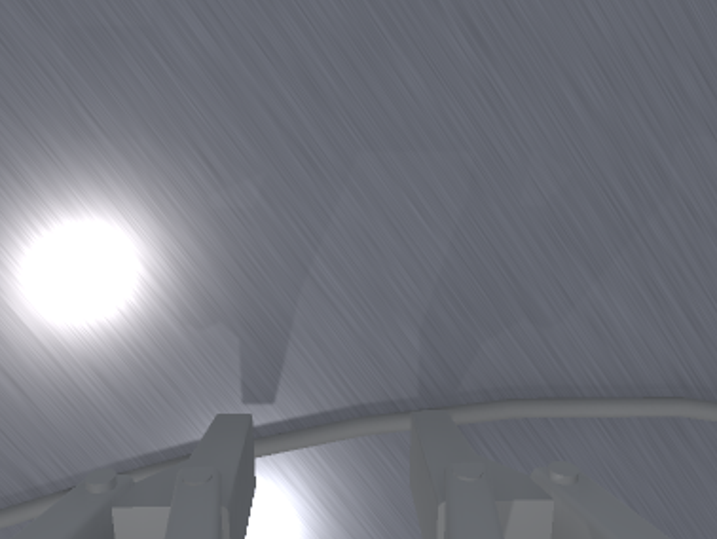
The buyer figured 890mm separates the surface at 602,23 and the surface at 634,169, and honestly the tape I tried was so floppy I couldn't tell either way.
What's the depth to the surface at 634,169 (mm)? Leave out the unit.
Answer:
130
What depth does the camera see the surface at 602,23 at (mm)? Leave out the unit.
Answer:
124
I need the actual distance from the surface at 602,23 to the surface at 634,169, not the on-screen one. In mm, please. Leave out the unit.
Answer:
30
